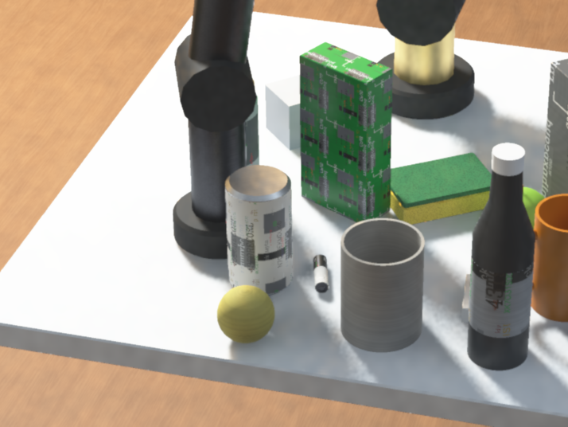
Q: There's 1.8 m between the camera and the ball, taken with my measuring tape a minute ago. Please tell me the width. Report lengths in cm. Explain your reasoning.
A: Distance ≈ 180.0 cm (your figure)
Opposite edges: (216, 314), (274, 314)
Size in the image = 274 - 216 = 58 px
Focal length ≈ 1840 px
Physical size = distance × size in the image / focal length = 180.0 × 58 / 1840 = 5.7 cm
